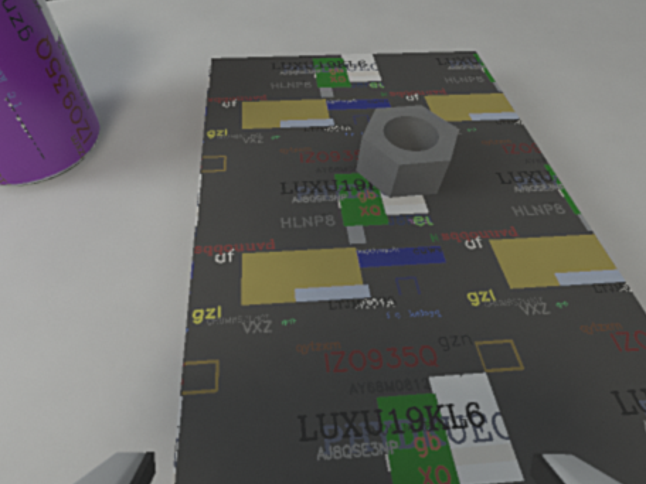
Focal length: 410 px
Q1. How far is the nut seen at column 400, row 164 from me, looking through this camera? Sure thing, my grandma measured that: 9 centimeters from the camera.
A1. 9 centimeters

